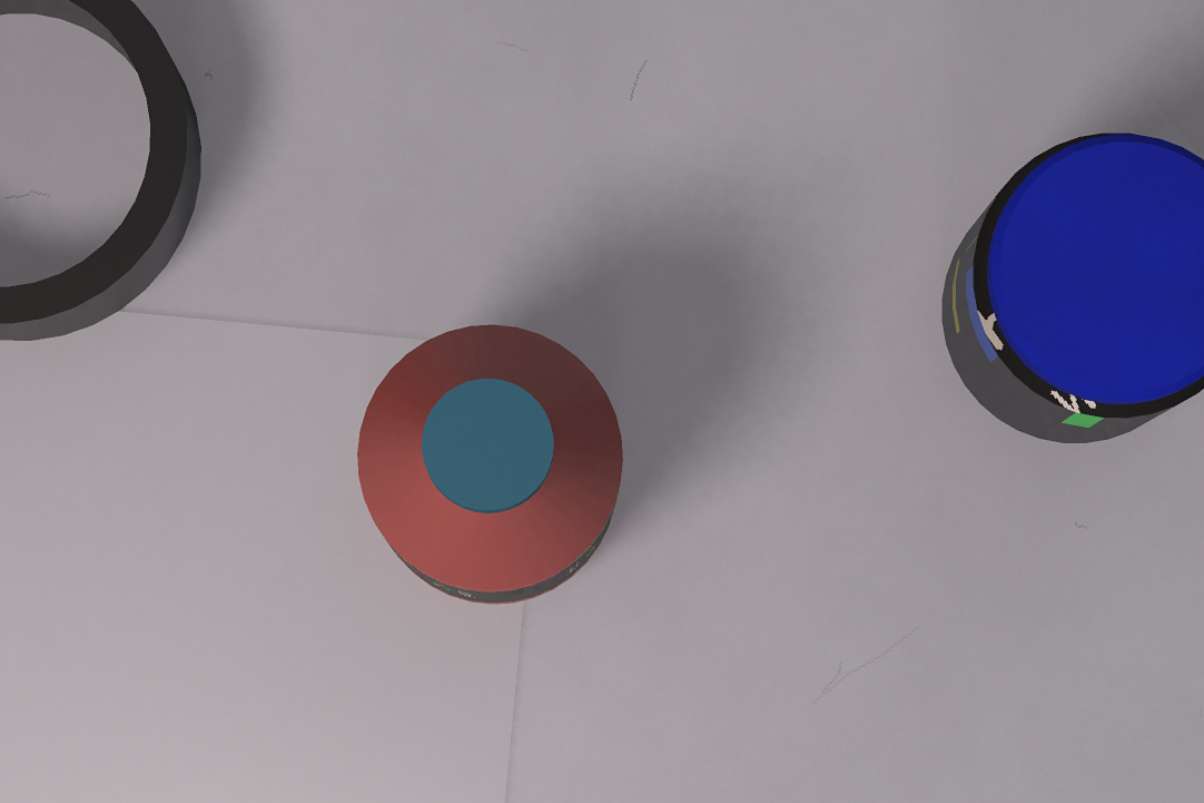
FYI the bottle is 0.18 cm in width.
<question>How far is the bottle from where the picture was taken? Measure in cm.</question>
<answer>108 cm.</answer>
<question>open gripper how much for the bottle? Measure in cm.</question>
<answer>It looks closer to 6 cm, so I'd double-check that 0.18 cm.</answer>
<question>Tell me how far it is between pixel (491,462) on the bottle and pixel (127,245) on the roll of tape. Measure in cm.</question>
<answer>15 cm.</answer>
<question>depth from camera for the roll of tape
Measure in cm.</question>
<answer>119 cm.</answer>
